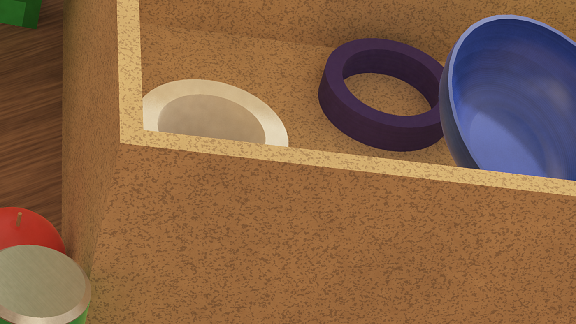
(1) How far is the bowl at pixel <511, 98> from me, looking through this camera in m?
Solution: 1.43m
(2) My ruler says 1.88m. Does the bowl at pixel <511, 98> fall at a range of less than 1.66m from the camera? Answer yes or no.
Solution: No
